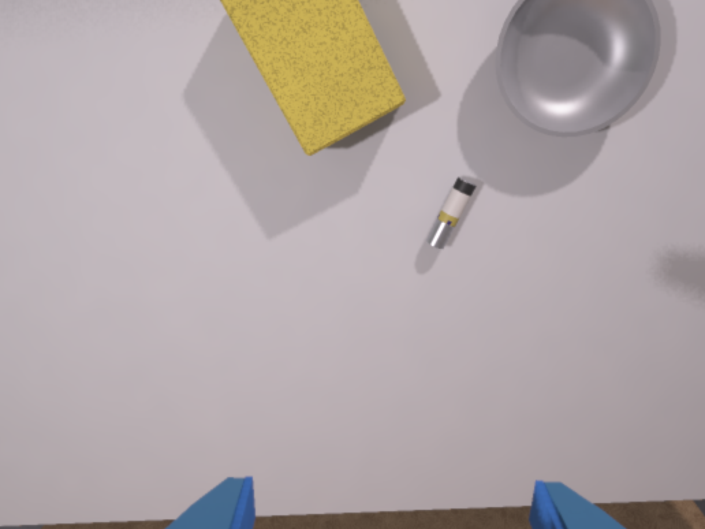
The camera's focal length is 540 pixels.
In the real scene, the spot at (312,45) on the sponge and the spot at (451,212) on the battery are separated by 14cm, point to point.
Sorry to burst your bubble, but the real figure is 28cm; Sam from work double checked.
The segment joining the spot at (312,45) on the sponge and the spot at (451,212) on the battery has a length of 28cm.
